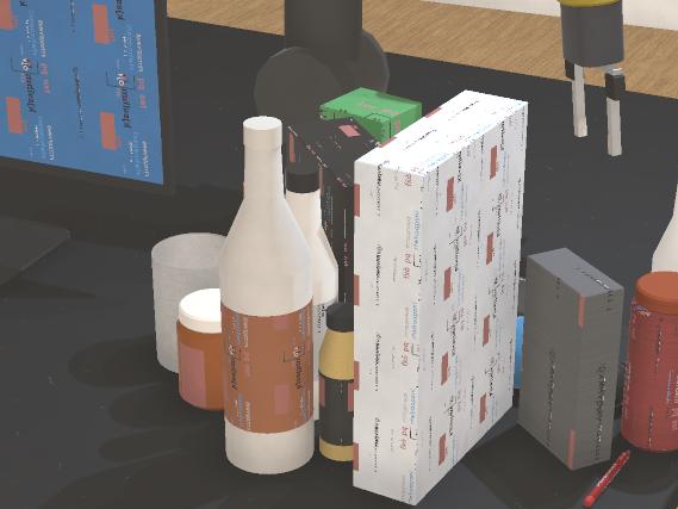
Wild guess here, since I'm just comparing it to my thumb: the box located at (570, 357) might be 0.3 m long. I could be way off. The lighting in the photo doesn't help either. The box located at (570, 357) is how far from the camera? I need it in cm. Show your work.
Real size ≈ 17.9 cm
Edges: (565, 463), (576, 255)
Size in the image = √((576 - 565)² + (463 - 255)²) = 208 px
Focal length ≈ 1640 px
Distance from the camera = focal length × real size / size in the image = 1640 × 17.9 / 208 = 141.1 cm
